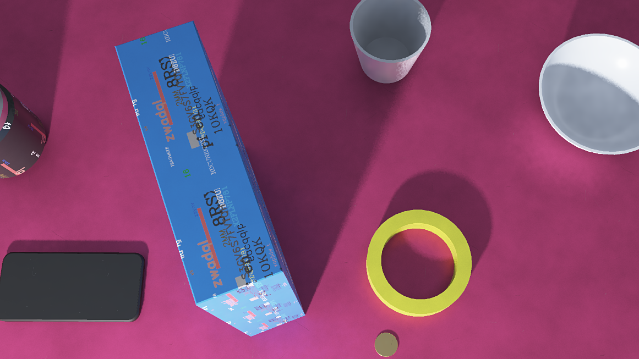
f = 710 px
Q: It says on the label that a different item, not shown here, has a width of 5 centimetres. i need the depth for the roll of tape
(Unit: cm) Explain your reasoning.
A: Actual size ≈ 10.3 cm
Edge pixels: (366, 263), (471, 263)
Apparent size = 471 − 366 = 105 px
Distance = focal length × actual size / apparent size = 710 × 10.3 / 105 = 69.6 cm
